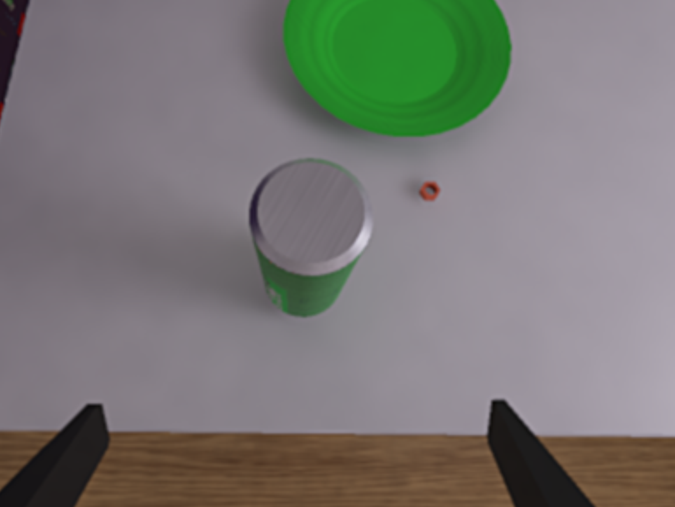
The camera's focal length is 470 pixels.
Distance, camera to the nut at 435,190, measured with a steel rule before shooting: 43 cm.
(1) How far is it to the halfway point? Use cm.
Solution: 21.5 cm
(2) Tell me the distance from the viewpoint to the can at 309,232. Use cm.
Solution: Around 23.9 cm
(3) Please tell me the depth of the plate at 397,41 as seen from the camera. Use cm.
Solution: Around 47.2 cm
